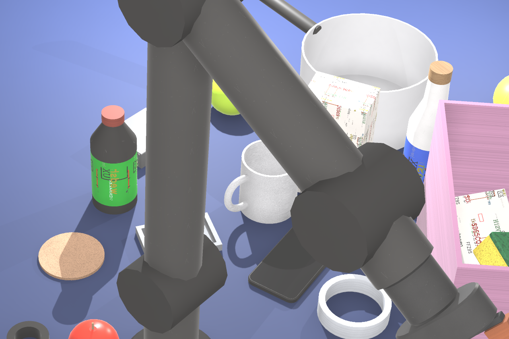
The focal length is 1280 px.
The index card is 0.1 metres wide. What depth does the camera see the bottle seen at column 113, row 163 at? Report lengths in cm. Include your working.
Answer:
Actual size ≈ 6.1 cm
Edges: (90, 159), (136, 159)
Apparent size = 136 − 90 = 46 px
Distance from the camera = focal length × actual size / apparent size = 1280 × 6.1 / 46 = 169.7 cm
